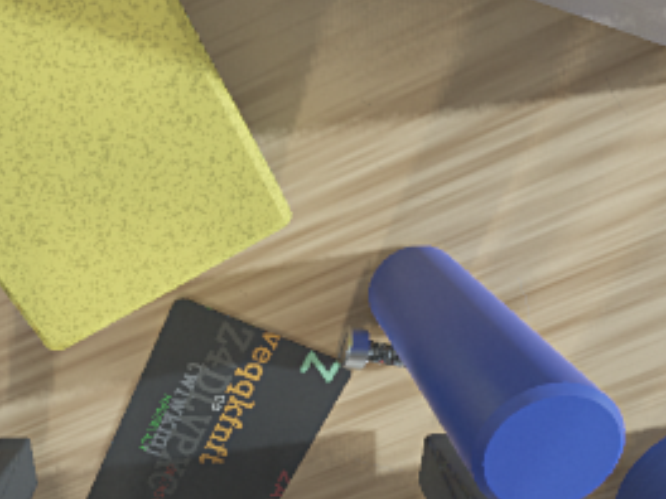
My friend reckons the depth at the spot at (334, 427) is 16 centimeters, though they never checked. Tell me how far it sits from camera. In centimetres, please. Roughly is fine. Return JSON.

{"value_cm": 19}

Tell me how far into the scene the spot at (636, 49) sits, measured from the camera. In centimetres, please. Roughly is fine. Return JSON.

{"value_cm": 17}

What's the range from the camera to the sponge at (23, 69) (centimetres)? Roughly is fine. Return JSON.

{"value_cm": 12}

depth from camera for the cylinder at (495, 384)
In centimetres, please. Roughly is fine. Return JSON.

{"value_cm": 11}

